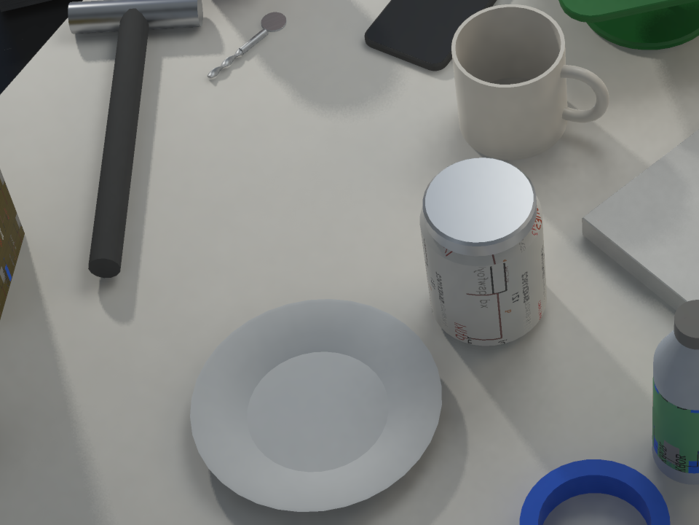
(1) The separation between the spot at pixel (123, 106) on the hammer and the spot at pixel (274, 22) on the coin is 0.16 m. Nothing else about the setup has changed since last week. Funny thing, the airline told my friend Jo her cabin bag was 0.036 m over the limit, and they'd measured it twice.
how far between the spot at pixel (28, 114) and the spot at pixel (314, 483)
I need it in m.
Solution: 0.45
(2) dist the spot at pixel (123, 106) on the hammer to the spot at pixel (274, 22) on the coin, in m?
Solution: 0.16
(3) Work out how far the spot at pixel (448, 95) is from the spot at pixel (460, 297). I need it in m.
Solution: 0.26
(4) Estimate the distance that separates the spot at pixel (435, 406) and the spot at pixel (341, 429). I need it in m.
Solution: 0.07
